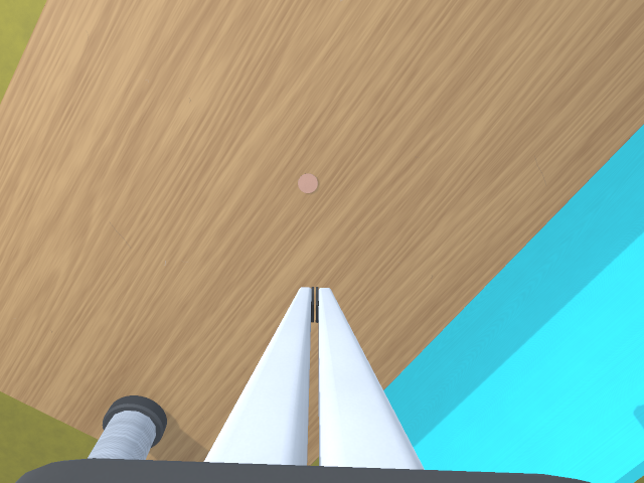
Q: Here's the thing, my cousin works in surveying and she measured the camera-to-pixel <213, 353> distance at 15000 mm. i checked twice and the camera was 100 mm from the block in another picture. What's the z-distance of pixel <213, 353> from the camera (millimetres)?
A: About 535 mm, going by the photo. Is 15000 mm a typo?
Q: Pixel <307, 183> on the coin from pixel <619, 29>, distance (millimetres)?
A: About 380 mm, straight-line.
